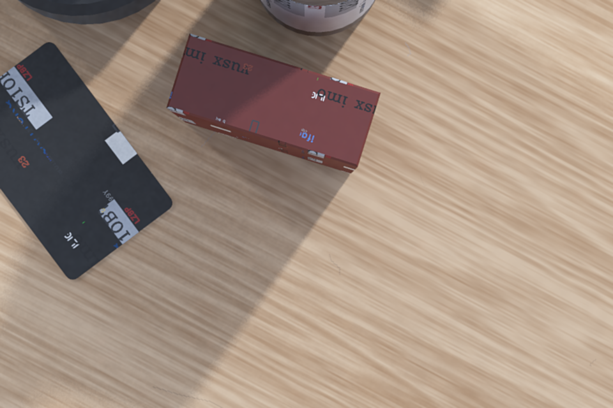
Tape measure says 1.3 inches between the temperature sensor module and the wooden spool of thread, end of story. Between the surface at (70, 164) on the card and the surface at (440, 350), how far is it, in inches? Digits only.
6.7

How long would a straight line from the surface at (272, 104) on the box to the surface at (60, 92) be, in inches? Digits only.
4.9

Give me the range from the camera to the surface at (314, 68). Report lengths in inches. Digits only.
24.9

